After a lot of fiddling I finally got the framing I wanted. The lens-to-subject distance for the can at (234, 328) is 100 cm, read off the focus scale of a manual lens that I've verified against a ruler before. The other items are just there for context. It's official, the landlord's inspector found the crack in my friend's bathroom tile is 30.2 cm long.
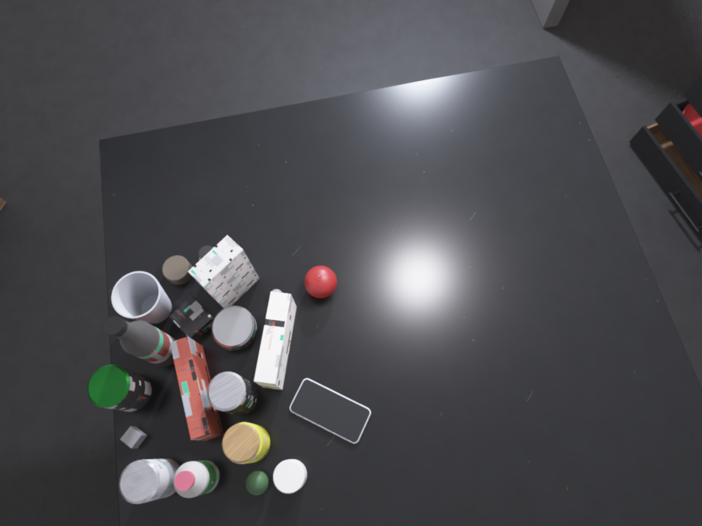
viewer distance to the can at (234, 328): 100 cm.
